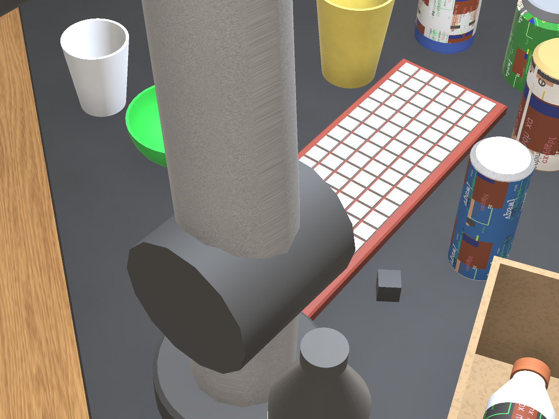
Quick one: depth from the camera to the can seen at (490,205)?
826 millimeters

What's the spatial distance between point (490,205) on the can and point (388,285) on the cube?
114 millimeters

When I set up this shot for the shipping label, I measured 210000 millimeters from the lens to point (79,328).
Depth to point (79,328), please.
About 853 millimeters, going by the photo. Is 210000 millimeters a typo?

